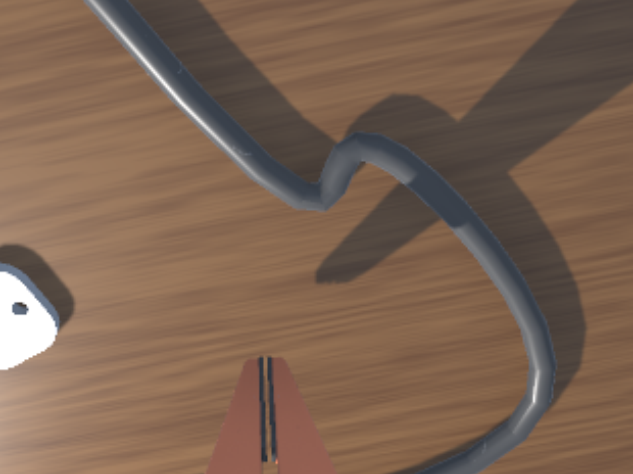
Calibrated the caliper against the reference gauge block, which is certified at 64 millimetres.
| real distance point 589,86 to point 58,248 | 122 millimetres |
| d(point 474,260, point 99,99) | 93 millimetres |
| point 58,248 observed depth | 162 millimetres |
